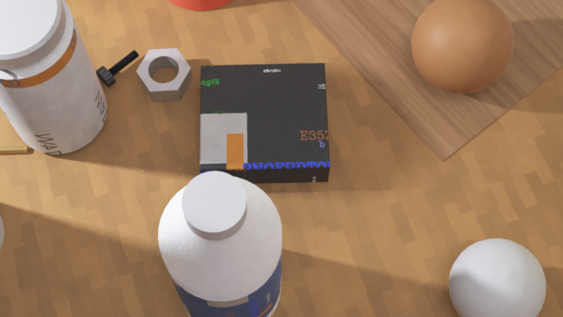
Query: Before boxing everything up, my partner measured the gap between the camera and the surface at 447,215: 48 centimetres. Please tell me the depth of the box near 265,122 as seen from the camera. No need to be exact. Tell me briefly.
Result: The range from the camera to the box near 265,122 is 48 centimetres.
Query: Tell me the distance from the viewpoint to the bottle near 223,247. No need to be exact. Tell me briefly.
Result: Relative to the camera, the bottle near 223,247 sits at a depth of 35 centimetres.
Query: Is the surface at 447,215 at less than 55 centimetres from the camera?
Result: yes
